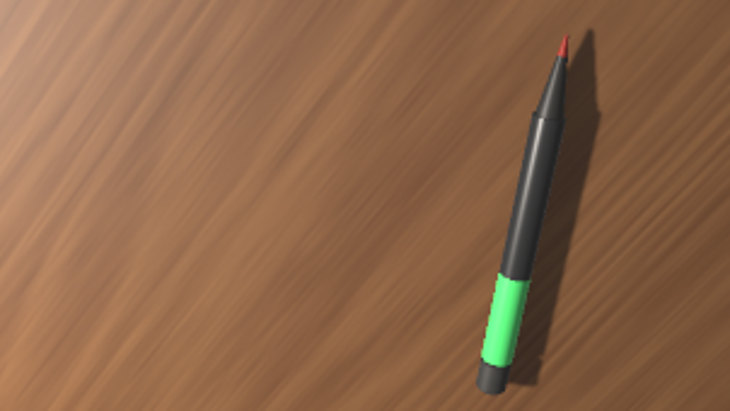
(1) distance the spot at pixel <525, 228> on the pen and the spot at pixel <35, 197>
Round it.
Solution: ~13 cm
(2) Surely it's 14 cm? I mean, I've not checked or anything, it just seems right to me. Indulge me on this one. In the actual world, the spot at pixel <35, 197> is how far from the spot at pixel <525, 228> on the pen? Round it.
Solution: ~13 cm
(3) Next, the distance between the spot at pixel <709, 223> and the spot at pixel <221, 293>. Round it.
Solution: ~14 cm
